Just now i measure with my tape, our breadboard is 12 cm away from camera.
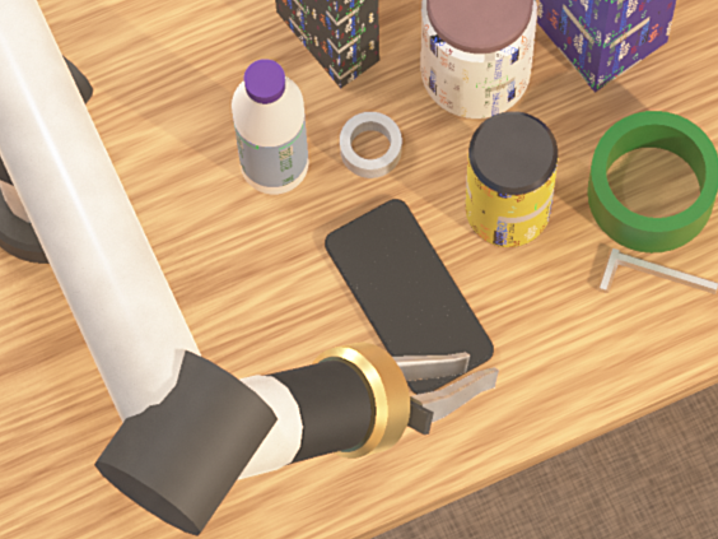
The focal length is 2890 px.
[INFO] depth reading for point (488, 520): 310 cm.
